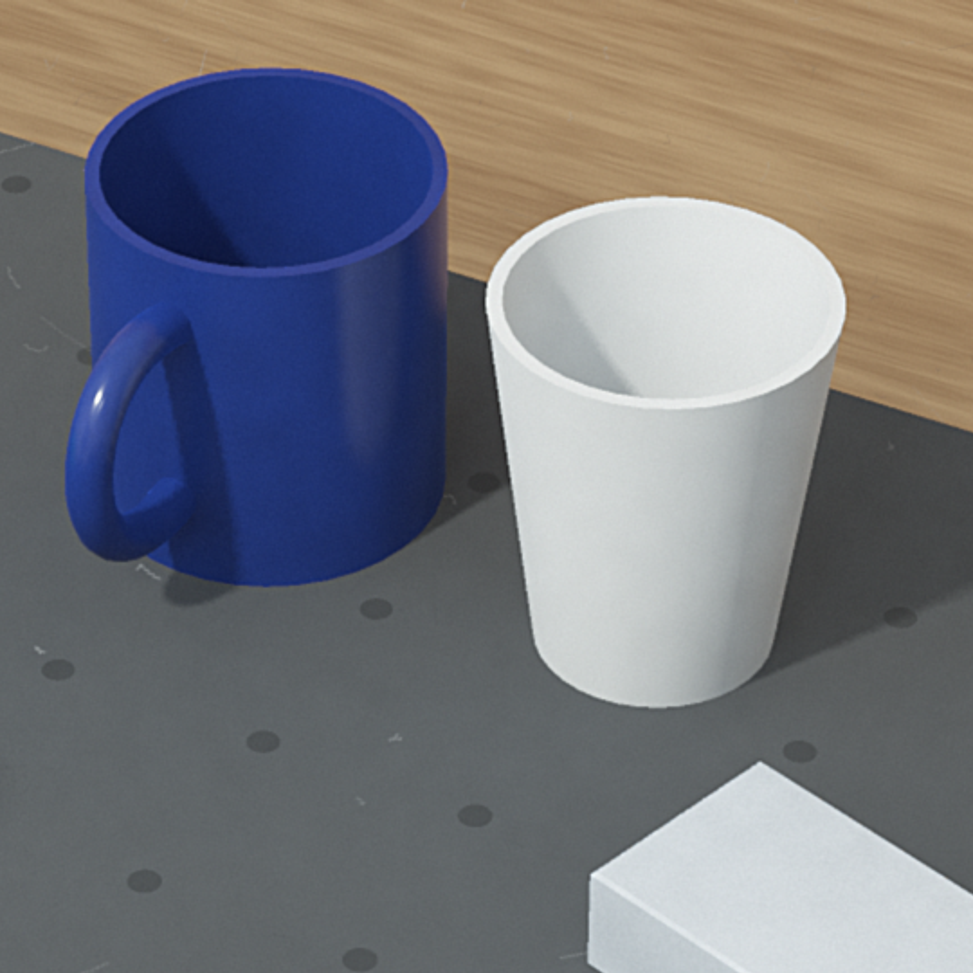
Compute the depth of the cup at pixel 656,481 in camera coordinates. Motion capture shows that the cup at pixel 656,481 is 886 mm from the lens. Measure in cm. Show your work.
Depth = 88.6 cm (given)
There's nothing to calculate: the depth is 88.6 cm.
